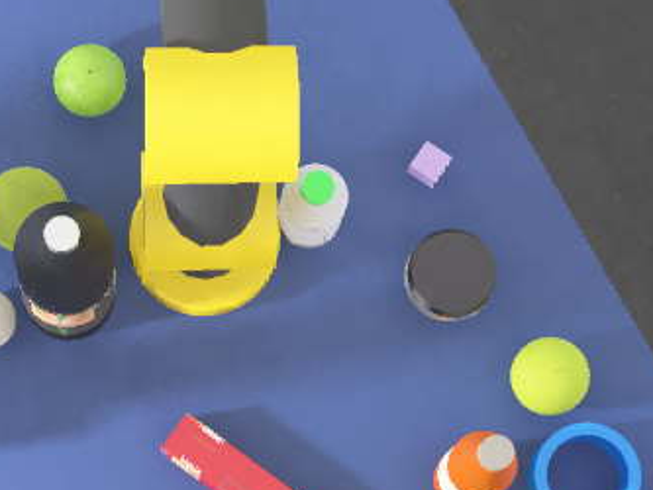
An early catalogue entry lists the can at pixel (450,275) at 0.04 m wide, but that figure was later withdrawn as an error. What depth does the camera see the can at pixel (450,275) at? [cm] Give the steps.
Actual size ≈ 8.7 cm
Opposite edges: (404, 275), (497, 275)
Size in pixels = 497 - 404 = 93 px
Focal length ≈ 2840 px
Distance from the camera = focal length * actual size / size in pixels = 2840 * 8.7 / 93 = 265.7 cm
